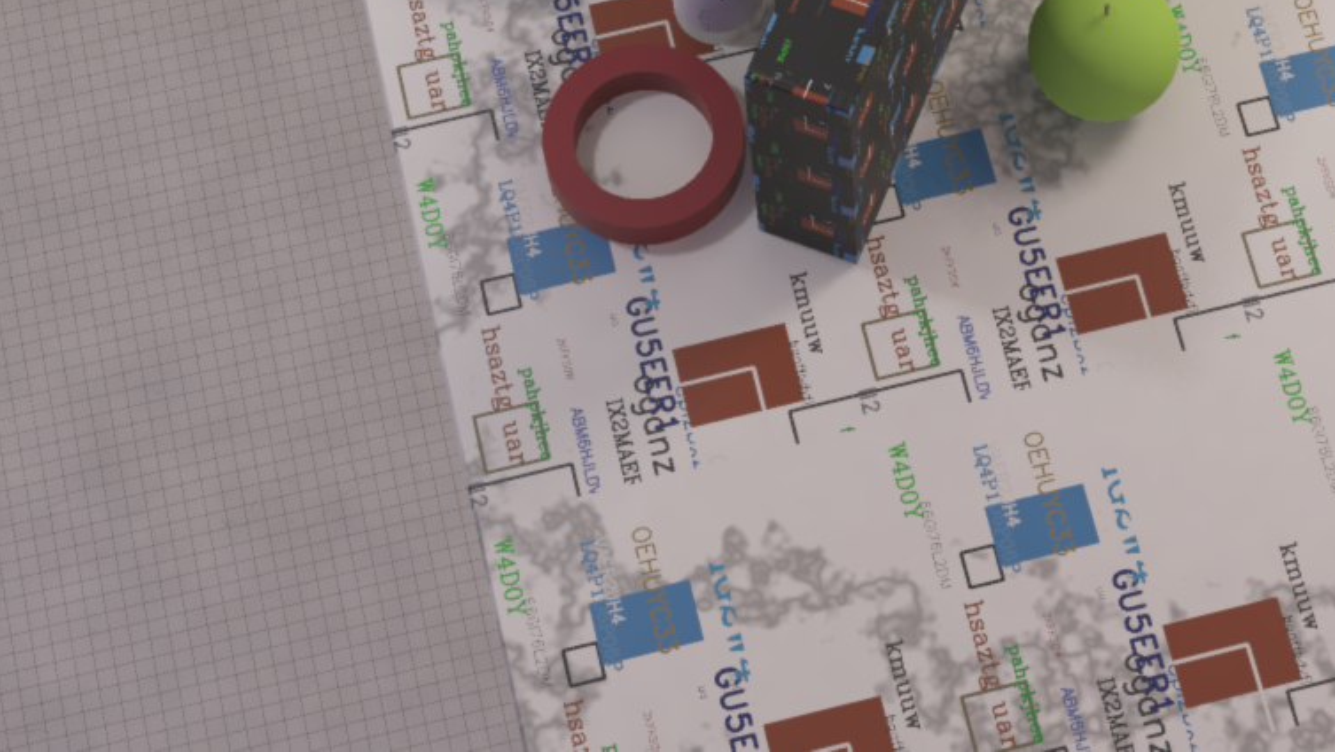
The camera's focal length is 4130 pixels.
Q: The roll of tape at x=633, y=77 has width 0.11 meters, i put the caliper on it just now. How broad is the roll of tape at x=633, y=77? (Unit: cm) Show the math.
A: Physical span ≈ 11.0 cm, as given
There's nothing to calculate: the width is 11.0 cm.
